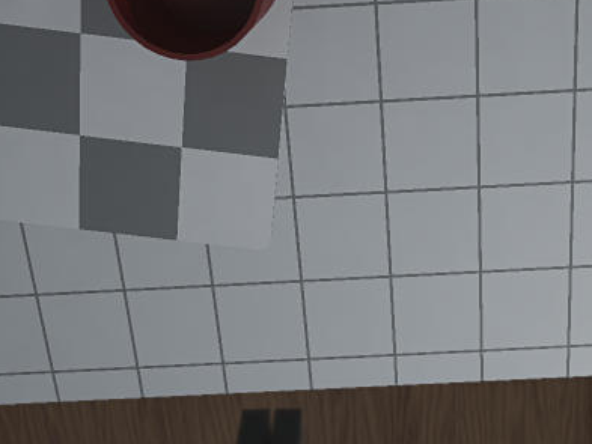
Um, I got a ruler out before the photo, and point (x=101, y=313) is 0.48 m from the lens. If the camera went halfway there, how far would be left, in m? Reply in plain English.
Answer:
It works out to 0.24 m.
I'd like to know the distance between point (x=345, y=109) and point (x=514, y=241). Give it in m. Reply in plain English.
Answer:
It comes to 0.117 m.
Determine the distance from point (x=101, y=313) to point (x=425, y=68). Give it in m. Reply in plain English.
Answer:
Straight line: 0.227 m.
